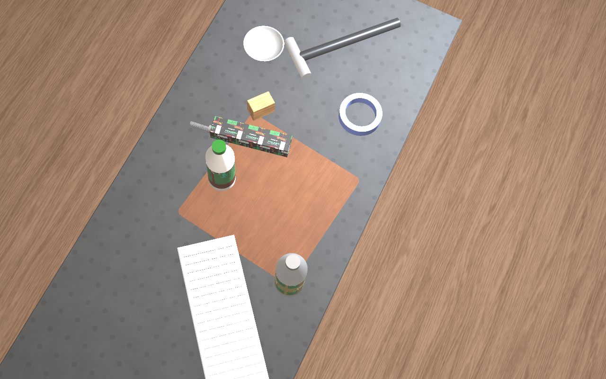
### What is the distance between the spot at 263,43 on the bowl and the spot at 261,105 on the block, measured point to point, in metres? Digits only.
0.2

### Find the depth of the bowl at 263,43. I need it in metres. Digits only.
1.93

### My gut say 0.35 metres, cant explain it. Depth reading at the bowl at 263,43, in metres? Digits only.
1.93

